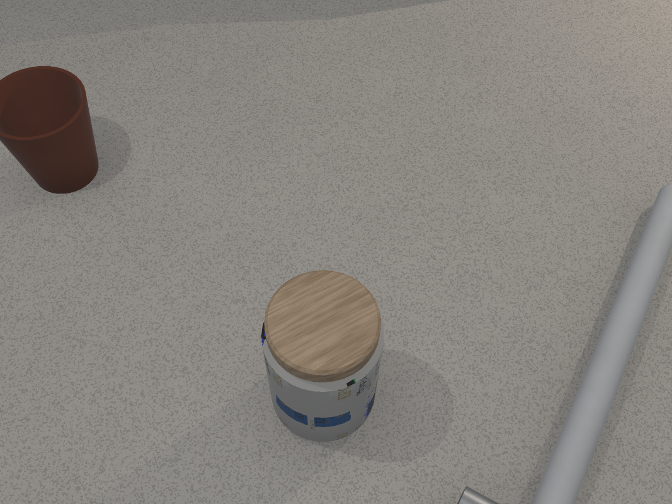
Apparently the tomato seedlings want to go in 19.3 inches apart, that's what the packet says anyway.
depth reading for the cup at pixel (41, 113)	24.3 inches
